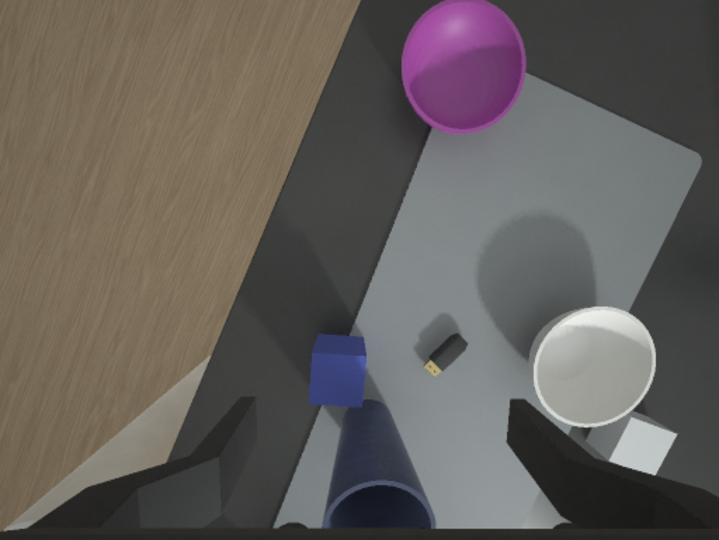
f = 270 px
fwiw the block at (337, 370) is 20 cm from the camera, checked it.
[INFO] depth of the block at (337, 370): 20 cm
